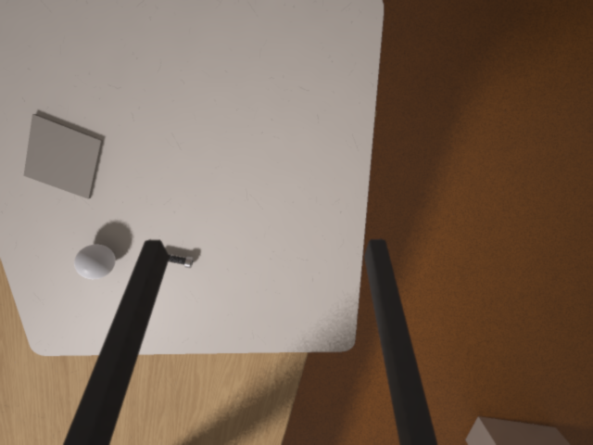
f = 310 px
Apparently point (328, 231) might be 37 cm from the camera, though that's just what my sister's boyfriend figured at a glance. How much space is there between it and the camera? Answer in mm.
about 323 mm
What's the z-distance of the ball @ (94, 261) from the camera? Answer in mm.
about 293 mm
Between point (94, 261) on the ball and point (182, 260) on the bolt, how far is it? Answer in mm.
about 76 mm
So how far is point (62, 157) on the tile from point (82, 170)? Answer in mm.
about 19 mm
